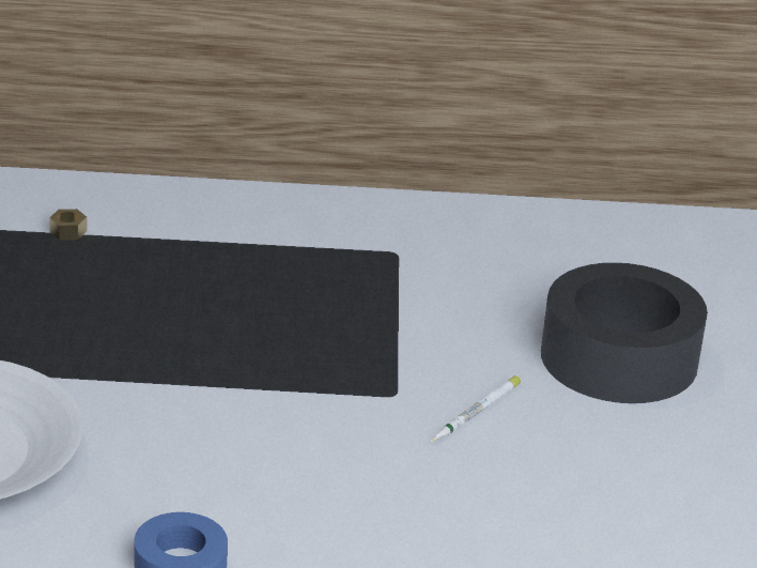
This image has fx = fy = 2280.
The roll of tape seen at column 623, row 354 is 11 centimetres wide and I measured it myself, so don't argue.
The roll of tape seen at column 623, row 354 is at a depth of 157 centimetres.
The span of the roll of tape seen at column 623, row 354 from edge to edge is 11 centimetres.
